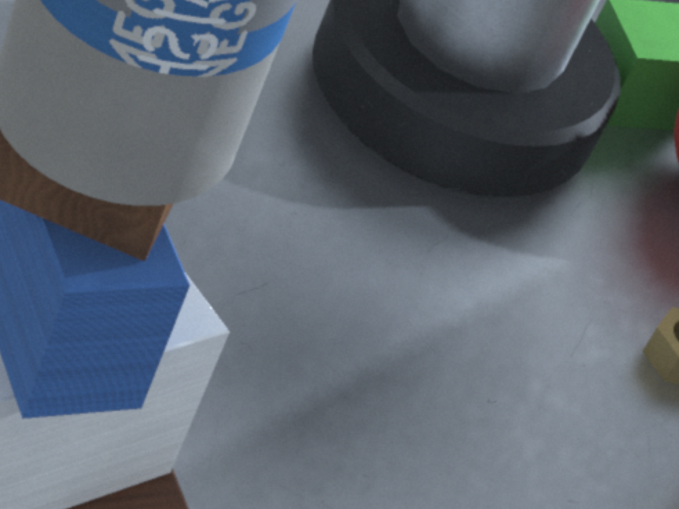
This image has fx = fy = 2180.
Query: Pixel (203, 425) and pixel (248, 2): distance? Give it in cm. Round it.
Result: 28 cm
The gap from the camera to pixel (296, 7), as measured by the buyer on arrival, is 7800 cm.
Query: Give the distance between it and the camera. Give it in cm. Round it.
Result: Roughly 89 cm. The 7800 cm figure must have the wrong number or unit.
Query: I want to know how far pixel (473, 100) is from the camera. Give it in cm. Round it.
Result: 83 cm
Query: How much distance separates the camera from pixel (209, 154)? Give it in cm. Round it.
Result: 49 cm
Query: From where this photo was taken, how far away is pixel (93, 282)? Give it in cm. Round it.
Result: 51 cm
